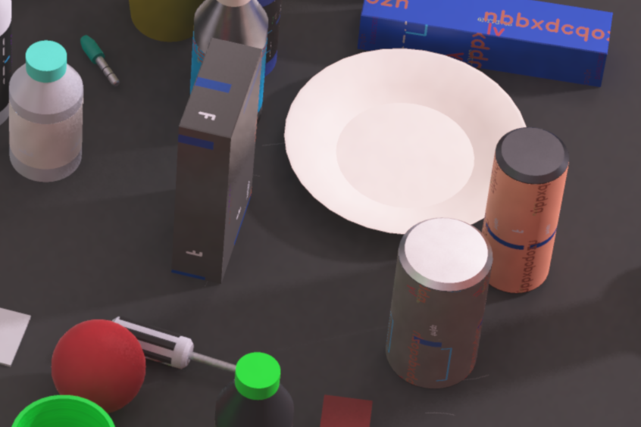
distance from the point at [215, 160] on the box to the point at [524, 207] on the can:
0.22 metres.
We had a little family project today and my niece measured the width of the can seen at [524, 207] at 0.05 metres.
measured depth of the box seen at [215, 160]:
2.28 metres.
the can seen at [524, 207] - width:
0.05 metres.
